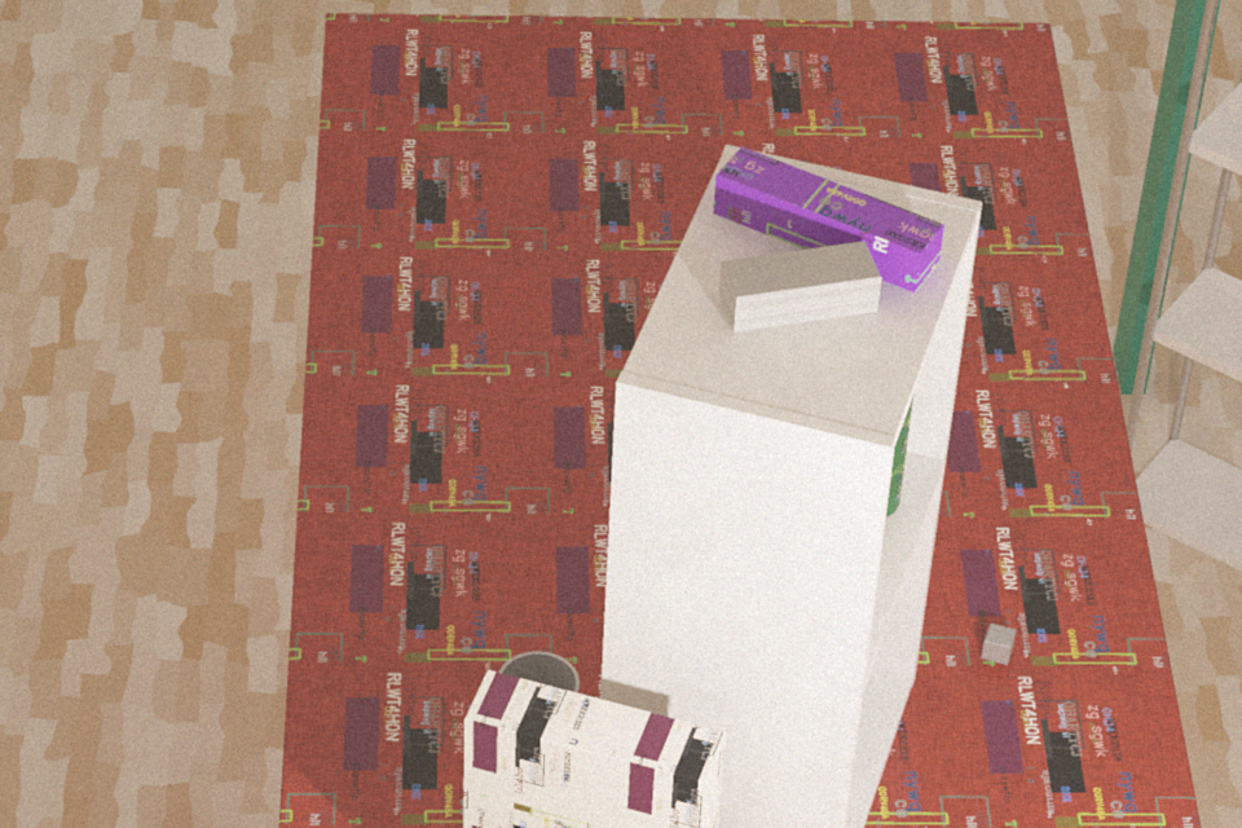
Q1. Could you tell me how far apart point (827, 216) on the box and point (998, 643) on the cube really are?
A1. A straight line from point (827, 216) on the box to point (998, 643) on the cube would be 2 ft long.

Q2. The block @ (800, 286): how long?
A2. The longest visible dimension of the block @ (800, 286) is 0.4 ft.

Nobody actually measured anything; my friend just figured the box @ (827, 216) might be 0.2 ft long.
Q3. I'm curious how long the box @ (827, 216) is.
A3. The span of the box @ (827, 216) along its longest direction is 0.6 ft.

